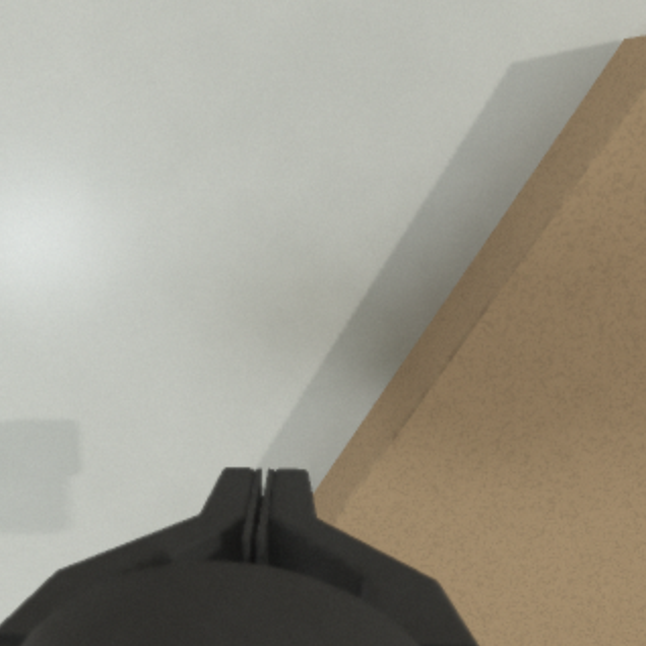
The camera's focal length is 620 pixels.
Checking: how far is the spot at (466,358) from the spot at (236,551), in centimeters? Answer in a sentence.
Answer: My estimate is 7.4 centimeters.
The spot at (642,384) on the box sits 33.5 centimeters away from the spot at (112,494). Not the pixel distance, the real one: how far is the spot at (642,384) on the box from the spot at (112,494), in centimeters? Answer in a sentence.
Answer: No need to estimate: it's 33.5 centimeters.
